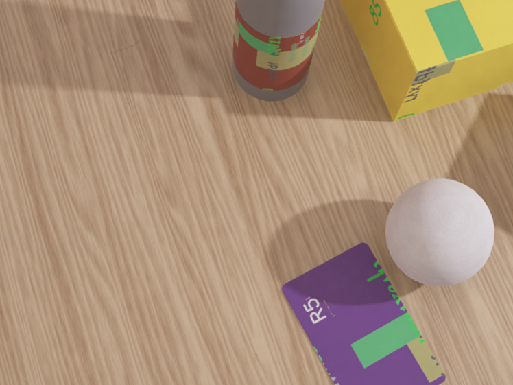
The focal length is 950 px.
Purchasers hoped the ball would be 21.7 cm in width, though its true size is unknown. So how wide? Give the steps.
Distance from the camera ≈ 48.6 cm
Endpoints: (401, 194), (478, 270)
Span in pixels = √((478 - 401)² + (270 - 194)²) = 108 px
True span = distance from the camera · span in pixels / focal length = 48.6 · 108 / 950 = 5.5 cm
